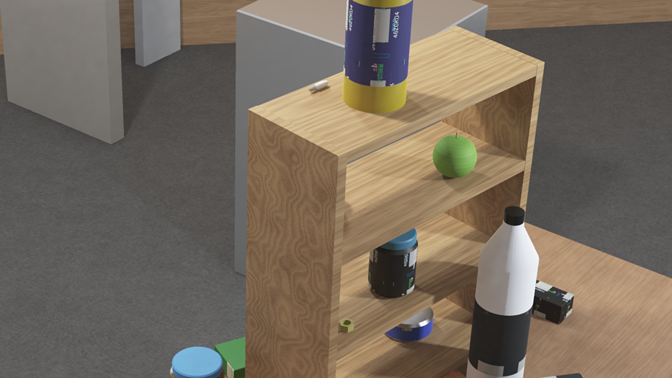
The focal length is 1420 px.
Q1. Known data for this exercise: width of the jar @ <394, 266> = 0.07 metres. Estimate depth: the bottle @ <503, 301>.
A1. 2.13 metres

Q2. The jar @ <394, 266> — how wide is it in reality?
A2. 0.07 metres

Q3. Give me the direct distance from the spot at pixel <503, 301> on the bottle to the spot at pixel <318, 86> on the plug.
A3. 0.44 metres

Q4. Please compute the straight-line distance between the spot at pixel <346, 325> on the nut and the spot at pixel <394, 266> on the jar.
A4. 0.12 metres

